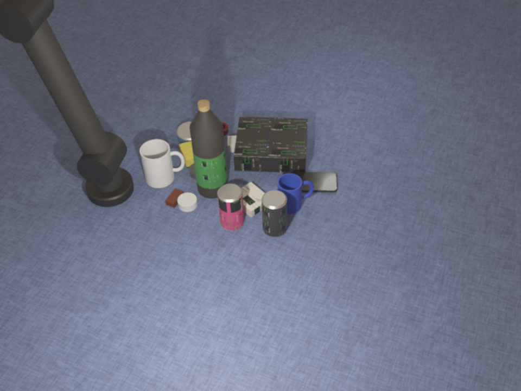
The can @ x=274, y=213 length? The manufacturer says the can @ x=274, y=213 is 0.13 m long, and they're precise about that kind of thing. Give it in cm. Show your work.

Actual size ≈ 13.0 cm (given)
So the length is 13.0 cm.
